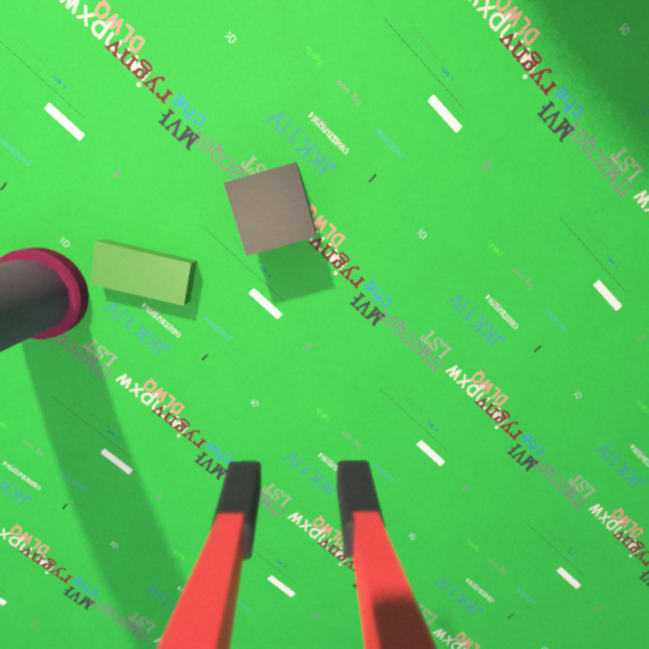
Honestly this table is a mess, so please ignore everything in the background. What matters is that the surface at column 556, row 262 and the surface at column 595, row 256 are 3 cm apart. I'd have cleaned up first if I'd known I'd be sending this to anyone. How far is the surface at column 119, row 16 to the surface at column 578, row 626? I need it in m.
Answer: 0.657 meters
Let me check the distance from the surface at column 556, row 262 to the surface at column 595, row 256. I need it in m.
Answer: 0.03 meters
